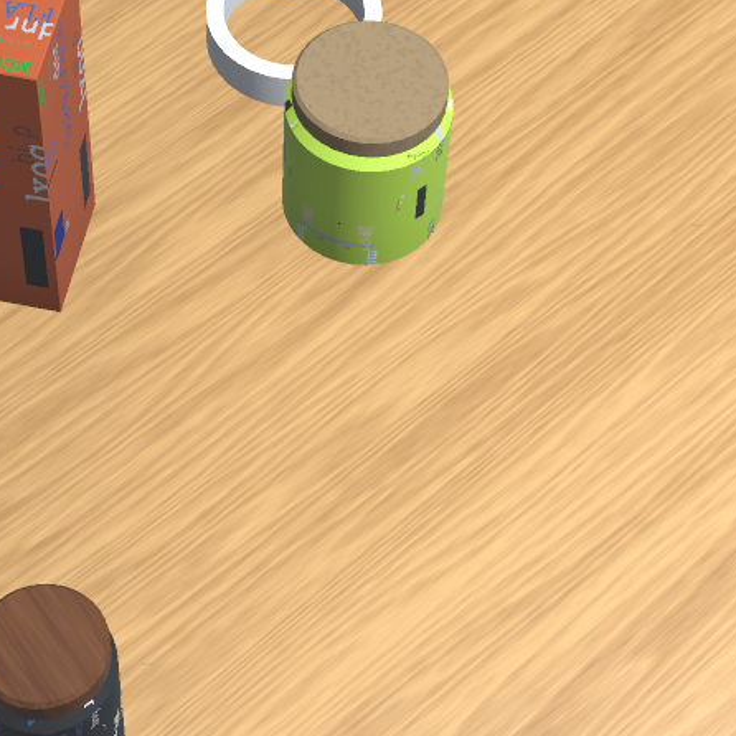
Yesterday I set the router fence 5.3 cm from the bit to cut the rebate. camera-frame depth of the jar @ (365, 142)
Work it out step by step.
Real span ≈ 12.4 cm
Opposite edges: (351, 262), (378, 21)
Span in the image = √((378 - 351)² + (262 - 21)²) = 243 px
Focal length ≈ 2430 px
Depth = focal length × real span / span in the image = 2430 × 12.4 / 243 = 124.0 cm
